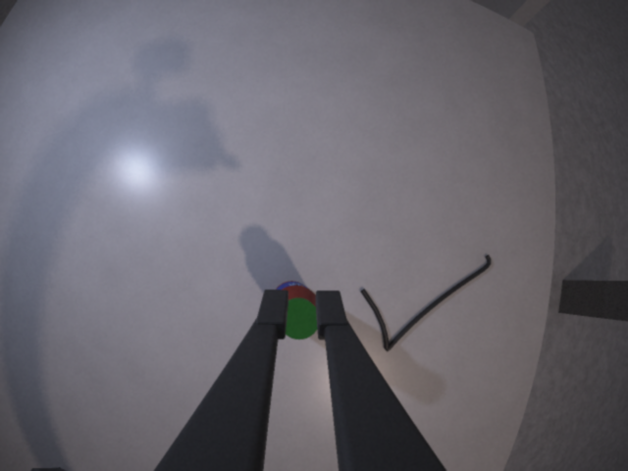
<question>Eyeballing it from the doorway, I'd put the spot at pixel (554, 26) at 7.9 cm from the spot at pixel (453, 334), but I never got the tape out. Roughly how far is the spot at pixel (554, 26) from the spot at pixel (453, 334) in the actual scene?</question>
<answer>~256.3 cm</answer>
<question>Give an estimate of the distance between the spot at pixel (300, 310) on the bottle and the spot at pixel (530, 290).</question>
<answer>~36.7 cm</answer>
